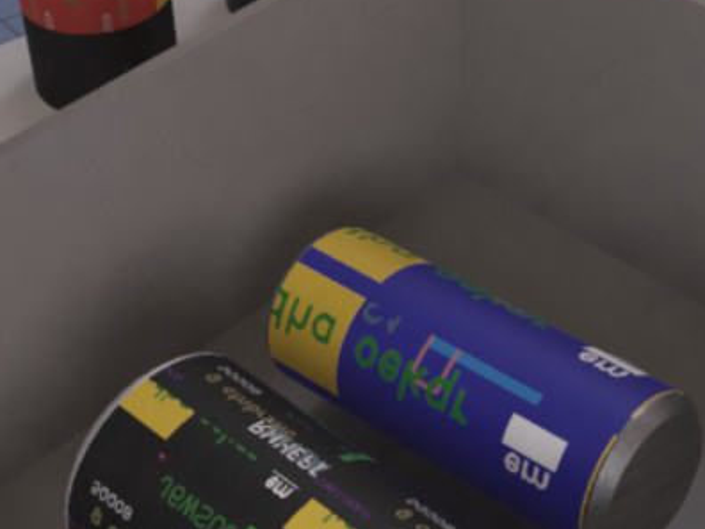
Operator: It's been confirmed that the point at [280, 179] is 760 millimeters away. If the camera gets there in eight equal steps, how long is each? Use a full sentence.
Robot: Going by the figure you gave, it's 95 millimeters.
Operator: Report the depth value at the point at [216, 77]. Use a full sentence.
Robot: Seen from the camera, the point at [216, 77] lies at a depth of 701 millimeters.
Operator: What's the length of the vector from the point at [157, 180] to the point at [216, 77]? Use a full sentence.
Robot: A string stretched from the point at [157, 180] to the point at [216, 77] would measure 47 millimeters.
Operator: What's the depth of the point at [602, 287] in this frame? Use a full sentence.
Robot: The camera sees the point at [602, 287] at a depth of 794 millimeters.
